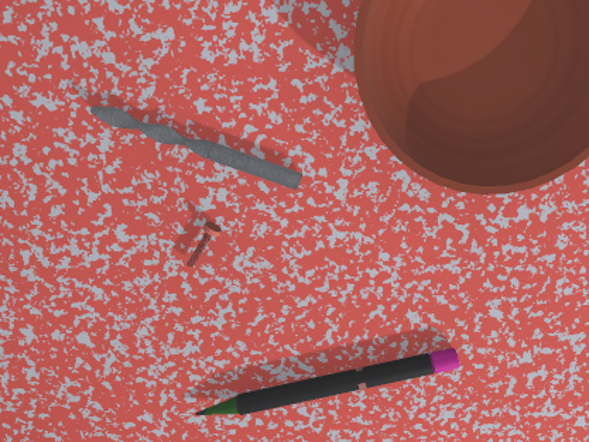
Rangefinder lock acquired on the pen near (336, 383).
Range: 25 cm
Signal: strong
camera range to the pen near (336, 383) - 25 cm
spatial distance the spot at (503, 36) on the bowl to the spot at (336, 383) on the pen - 17.1 cm
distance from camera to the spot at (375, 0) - 17.7 cm
